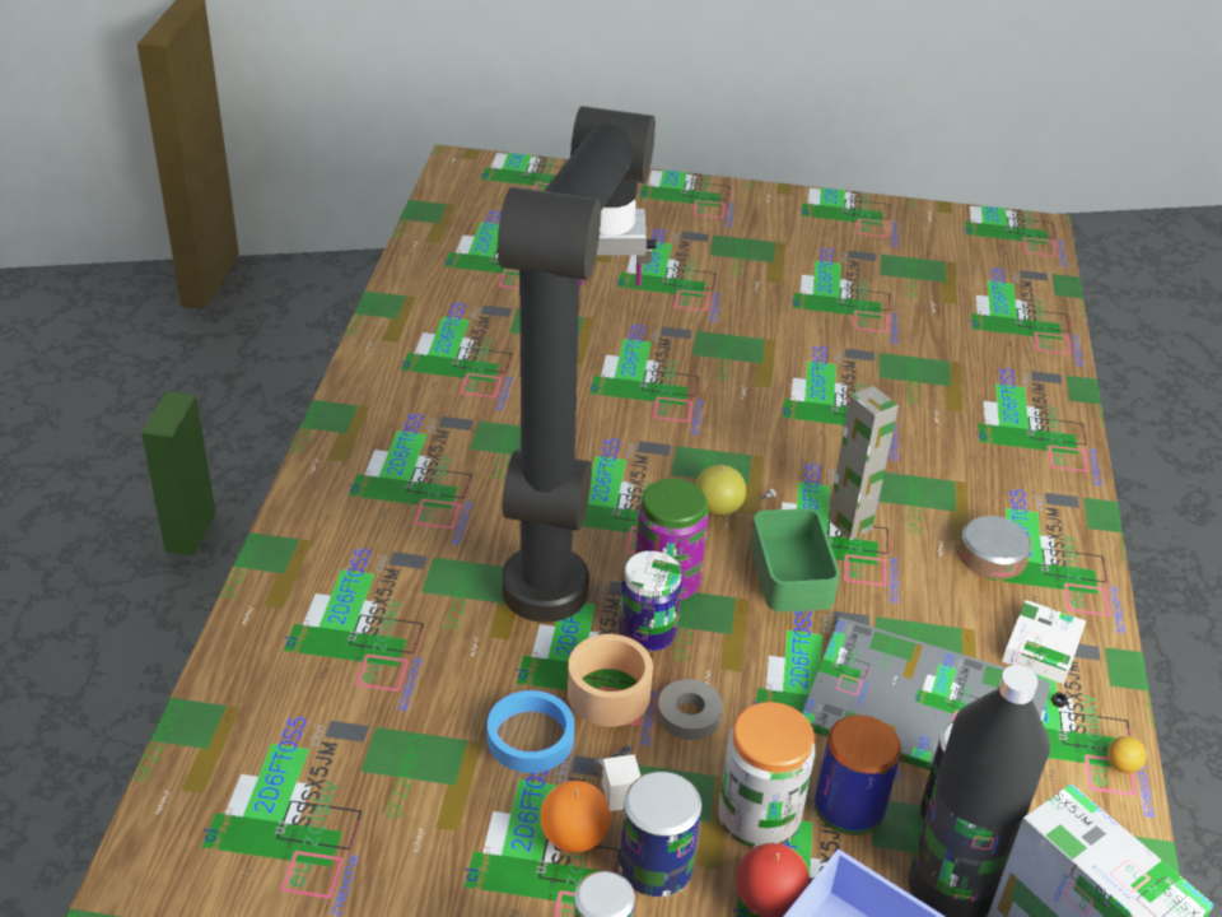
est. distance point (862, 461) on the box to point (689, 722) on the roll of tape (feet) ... 1.3
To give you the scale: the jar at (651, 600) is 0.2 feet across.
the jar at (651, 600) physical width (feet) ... 0.2
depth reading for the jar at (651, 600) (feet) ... 5.2
